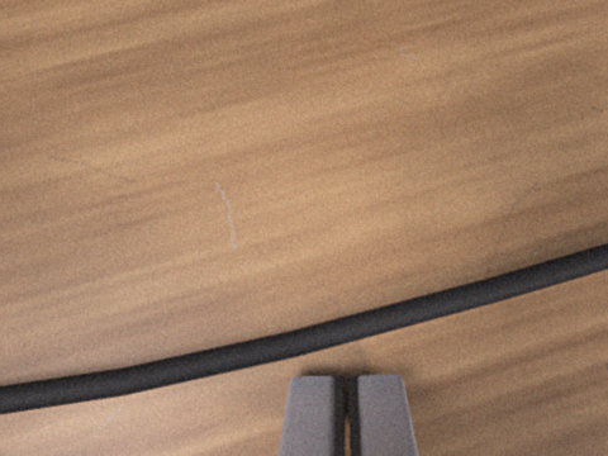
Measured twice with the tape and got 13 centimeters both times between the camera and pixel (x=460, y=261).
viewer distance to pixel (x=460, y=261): 13 centimeters.
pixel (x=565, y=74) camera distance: 14 centimeters.
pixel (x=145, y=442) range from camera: 12 centimeters.
